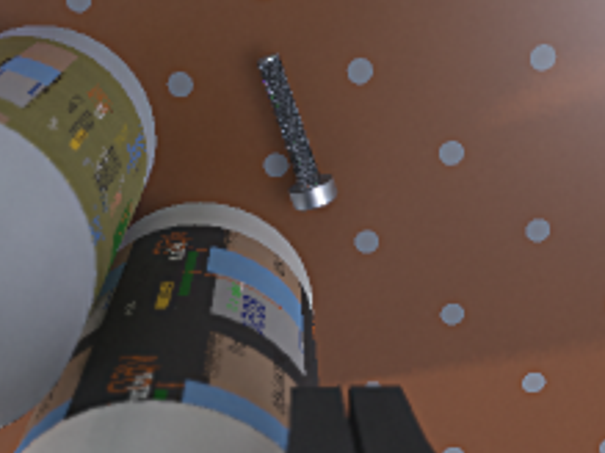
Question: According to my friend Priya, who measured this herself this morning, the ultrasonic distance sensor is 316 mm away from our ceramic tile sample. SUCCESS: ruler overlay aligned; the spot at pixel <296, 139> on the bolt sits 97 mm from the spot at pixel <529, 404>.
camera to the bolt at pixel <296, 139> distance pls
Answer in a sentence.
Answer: The camera is 240 mm from the bolt at pixel <296, 139>.

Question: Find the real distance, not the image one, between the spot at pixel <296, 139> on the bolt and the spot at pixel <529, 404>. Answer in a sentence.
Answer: It comes to 97 mm.

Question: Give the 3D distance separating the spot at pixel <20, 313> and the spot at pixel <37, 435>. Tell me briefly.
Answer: Straight line: 30 mm.

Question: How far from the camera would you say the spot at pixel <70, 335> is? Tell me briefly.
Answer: Depth: 151 mm.

